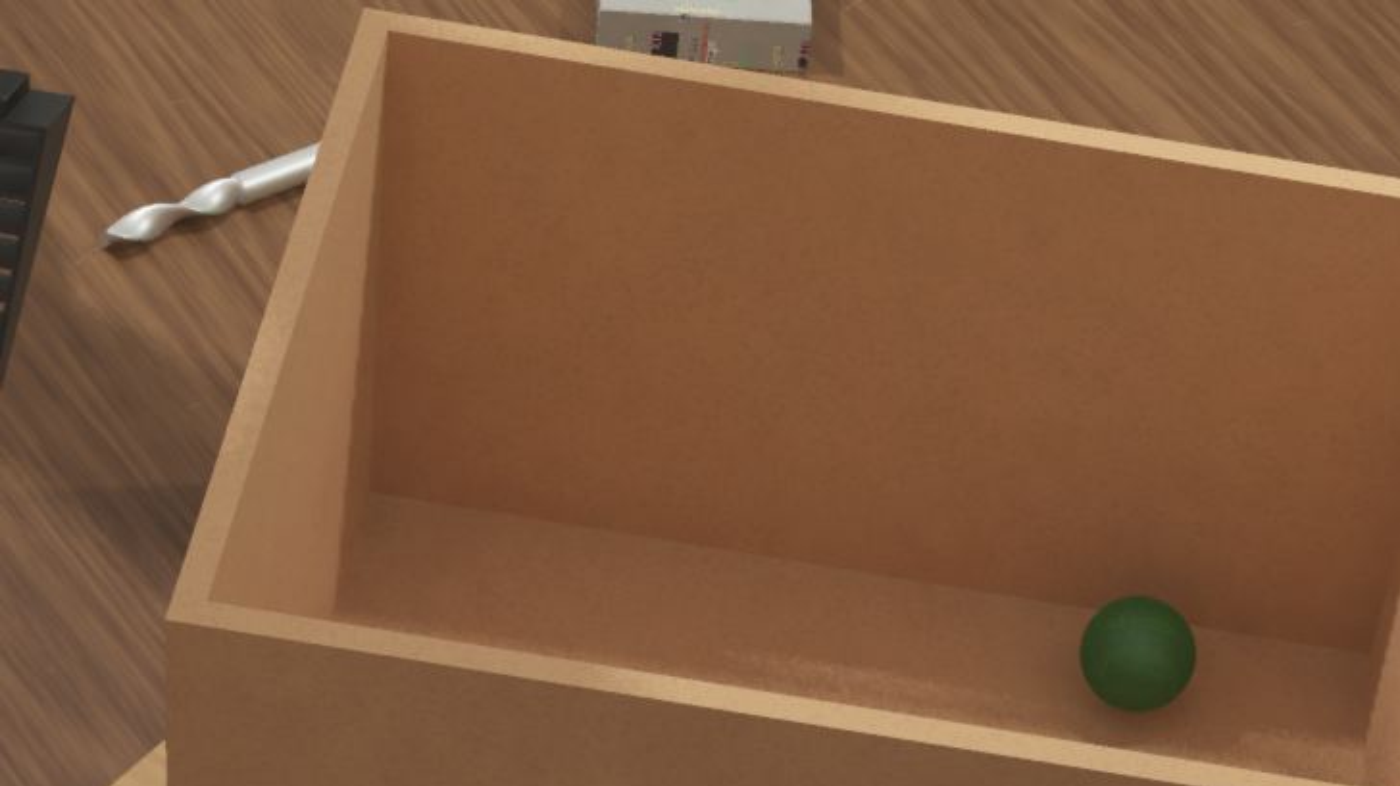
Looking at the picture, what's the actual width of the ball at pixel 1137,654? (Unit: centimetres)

I'd estimate 4 centimetres.

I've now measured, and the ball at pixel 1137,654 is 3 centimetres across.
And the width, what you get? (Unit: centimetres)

3 centimetres

